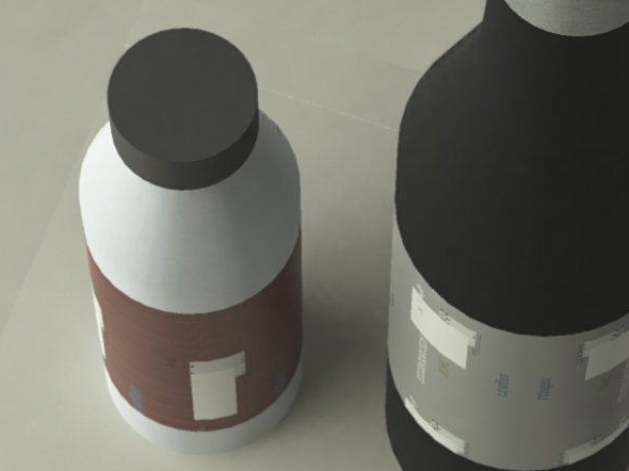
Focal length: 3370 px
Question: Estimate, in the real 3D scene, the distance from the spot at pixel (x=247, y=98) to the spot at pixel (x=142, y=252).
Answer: 45 mm

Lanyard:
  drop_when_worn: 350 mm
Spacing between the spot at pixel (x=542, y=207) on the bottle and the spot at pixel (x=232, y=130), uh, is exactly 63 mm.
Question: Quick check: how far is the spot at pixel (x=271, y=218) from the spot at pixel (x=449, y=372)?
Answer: 46 mm

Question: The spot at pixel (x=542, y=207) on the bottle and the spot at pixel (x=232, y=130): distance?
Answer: 63 mm

